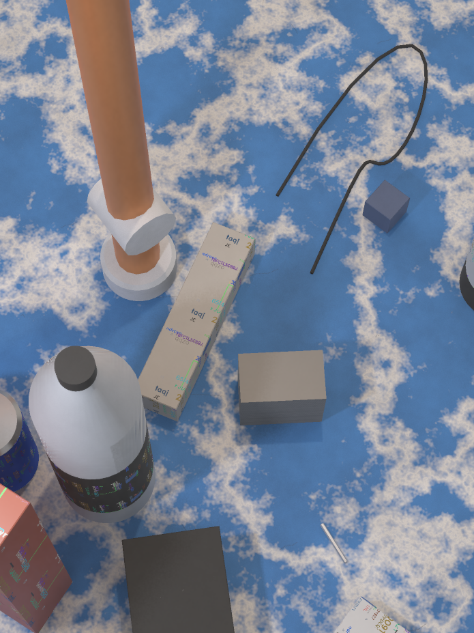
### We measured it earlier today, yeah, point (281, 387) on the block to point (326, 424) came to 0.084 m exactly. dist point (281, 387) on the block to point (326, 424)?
That's given as 0.084 m.

